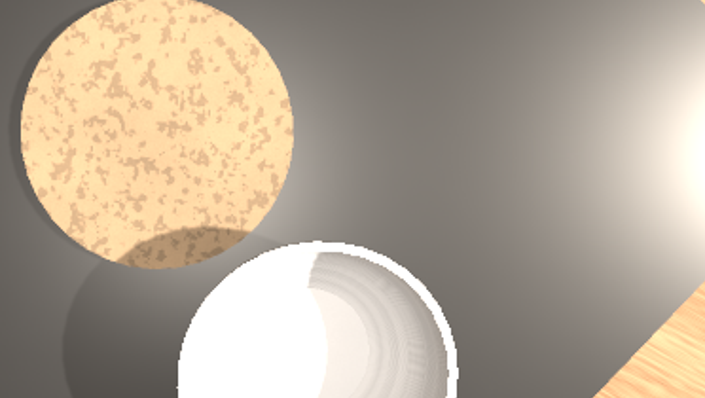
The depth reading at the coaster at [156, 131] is 27 centimeters.
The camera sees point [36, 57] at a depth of 26 centimeters.
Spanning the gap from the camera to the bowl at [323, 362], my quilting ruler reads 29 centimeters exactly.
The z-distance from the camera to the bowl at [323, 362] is 29 centimeters.
